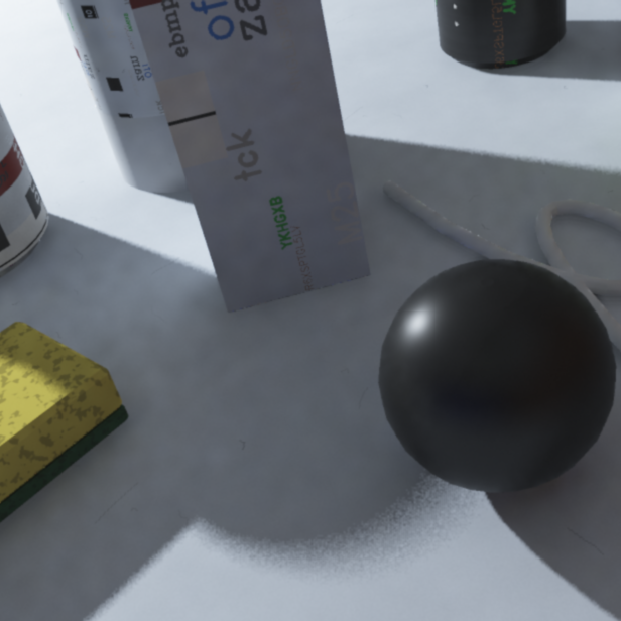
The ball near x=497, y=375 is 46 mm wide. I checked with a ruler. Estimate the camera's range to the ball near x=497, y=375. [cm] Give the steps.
Real size = 4.6 cm (your figure)
Edges: (379, 376), (615, 376)
Apparent size = 615 - 379 = 236 px
Focal length: about 920 px
Distance from the camera = focal length * real size / apparent size = 920 * 4.6 / 236 = 17.9 cm
